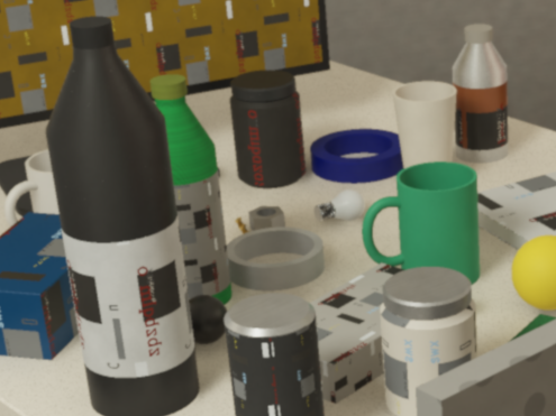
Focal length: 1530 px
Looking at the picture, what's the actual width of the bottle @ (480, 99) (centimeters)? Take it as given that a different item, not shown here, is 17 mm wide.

5.5 cm

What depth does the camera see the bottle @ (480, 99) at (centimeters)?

165.9 cm

